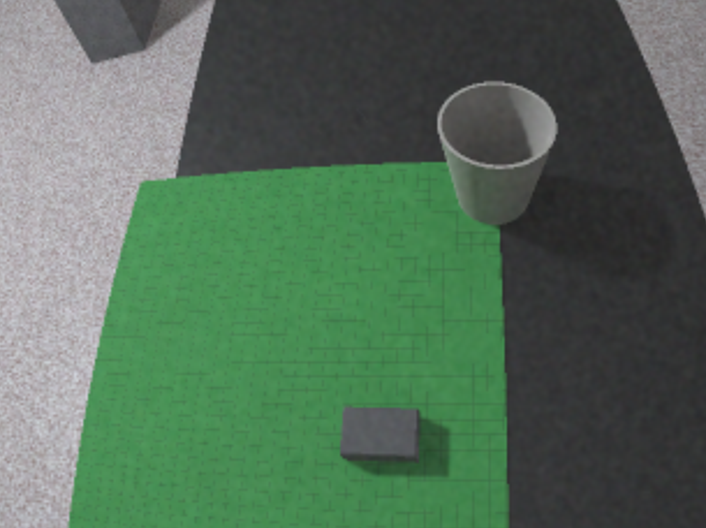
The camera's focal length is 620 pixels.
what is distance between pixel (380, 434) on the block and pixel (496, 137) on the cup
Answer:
270 mm
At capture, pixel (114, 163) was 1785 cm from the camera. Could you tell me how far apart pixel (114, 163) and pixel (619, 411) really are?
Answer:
1697 mm
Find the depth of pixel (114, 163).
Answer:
1785 cm can't be right. It looks like about 1785 mm.
